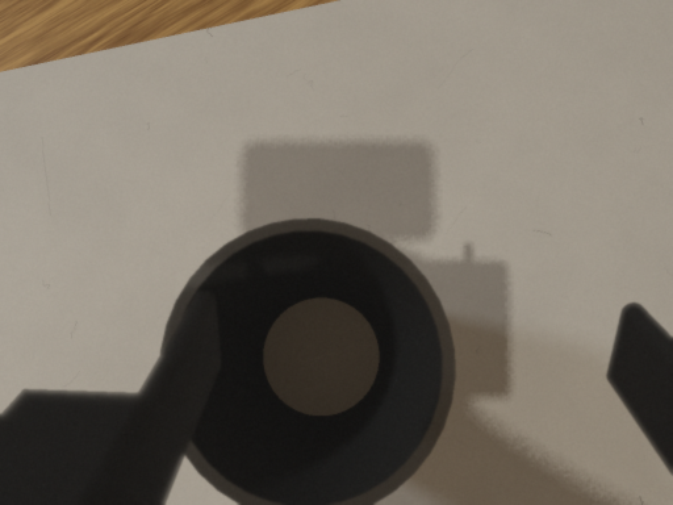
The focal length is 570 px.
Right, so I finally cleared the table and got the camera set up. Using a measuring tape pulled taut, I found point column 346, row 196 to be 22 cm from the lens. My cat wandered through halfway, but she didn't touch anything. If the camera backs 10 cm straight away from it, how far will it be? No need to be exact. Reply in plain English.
That would be 32 cm.
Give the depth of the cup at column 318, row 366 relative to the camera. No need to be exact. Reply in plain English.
The camera sees the cup at column 318, row 366 at a depth of 21 cm.
